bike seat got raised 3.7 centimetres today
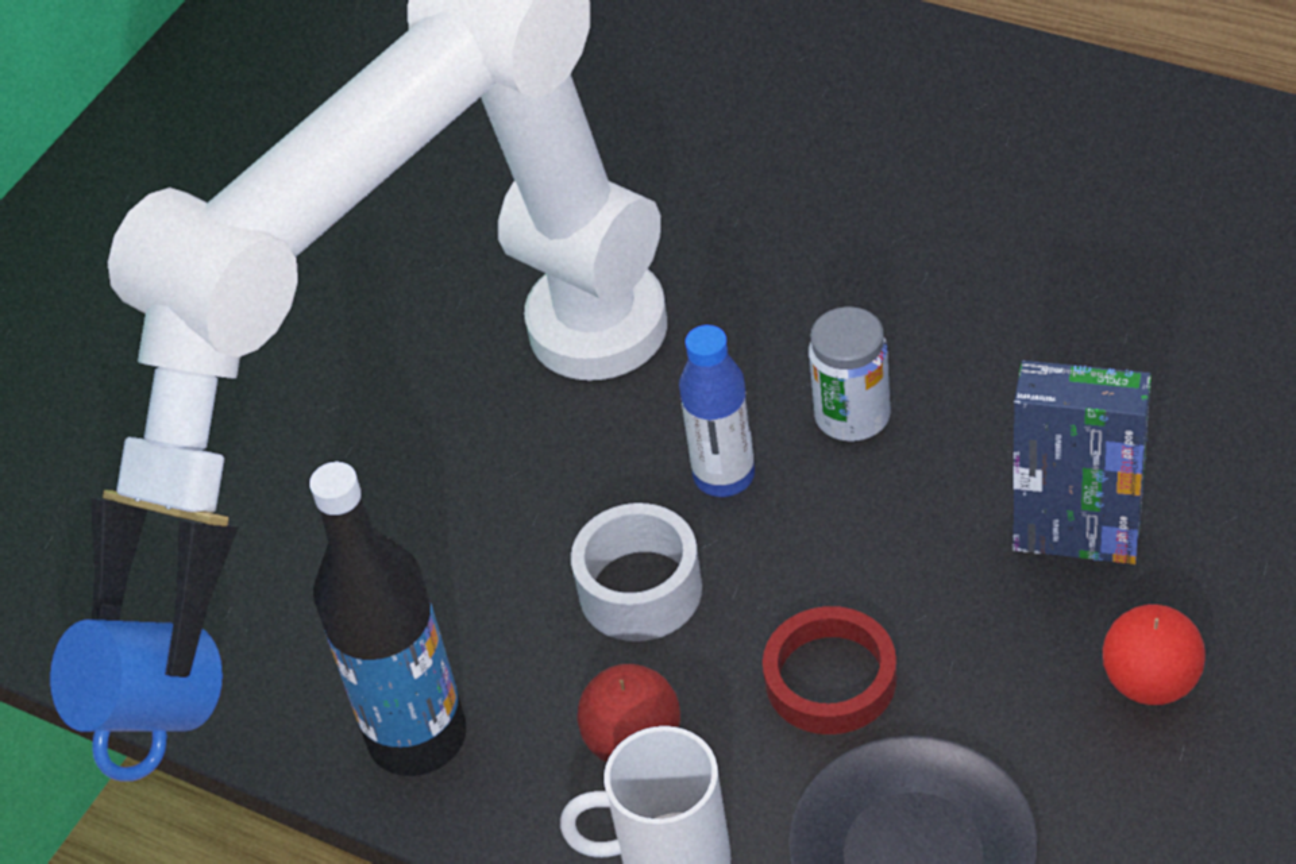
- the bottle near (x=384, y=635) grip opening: 7 centimetres
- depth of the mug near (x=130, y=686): 168 centimetres
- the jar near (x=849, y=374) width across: 6 centimetres
